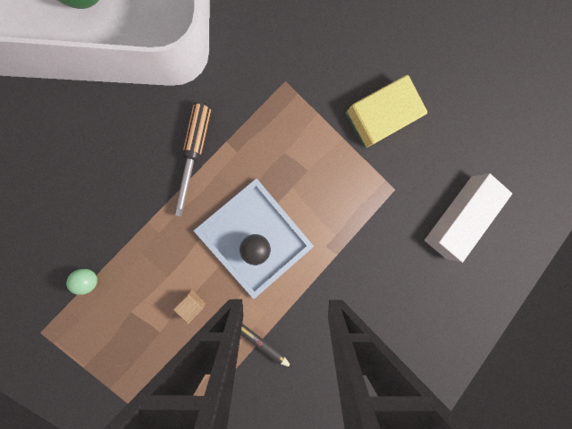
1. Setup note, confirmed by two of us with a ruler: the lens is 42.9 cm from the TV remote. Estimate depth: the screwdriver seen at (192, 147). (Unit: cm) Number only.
37.5
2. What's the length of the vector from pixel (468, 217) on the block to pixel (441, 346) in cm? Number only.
19.3
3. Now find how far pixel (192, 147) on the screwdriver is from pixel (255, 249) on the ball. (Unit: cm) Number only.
15
